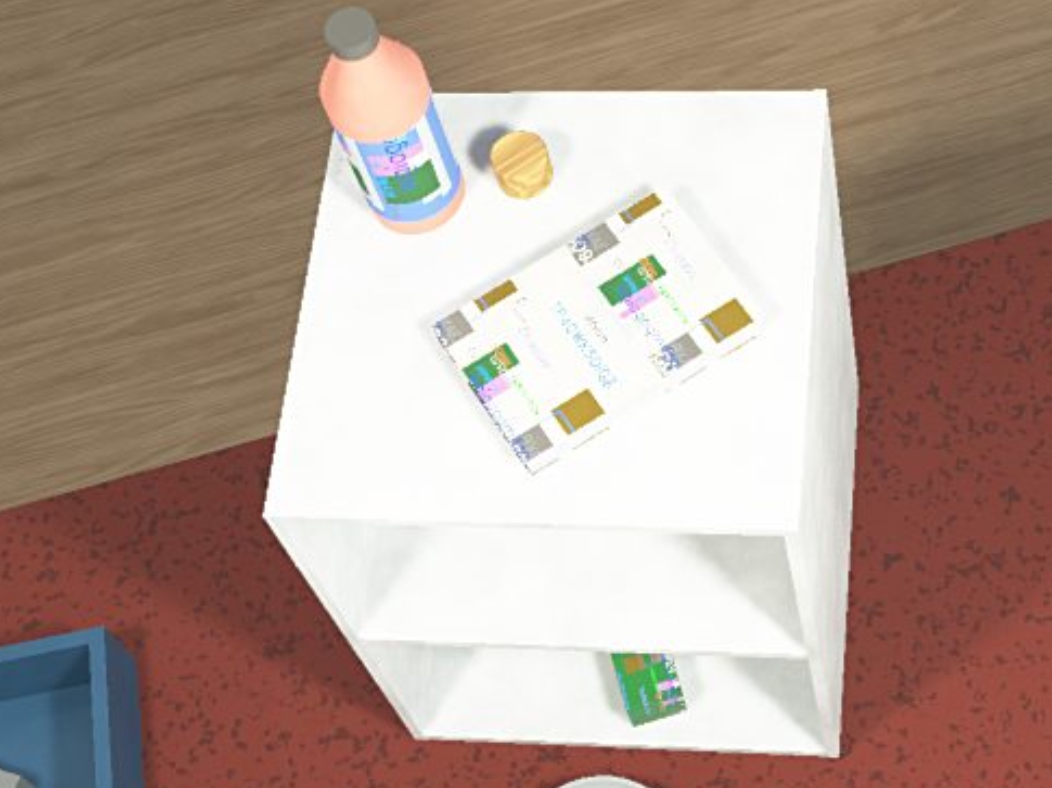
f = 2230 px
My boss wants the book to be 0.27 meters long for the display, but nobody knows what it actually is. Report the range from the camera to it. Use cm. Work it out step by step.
Actual size ~ 17.0 cm
Endpoints: (483, 400), (717, 255)
Size in the image = sqrt((717 - 483)**2 + (400 - 255)**2) = 275 px
Depth = focal length * actual size / size in the image = 2230 * 17.0 / 275 = 137.9 cm
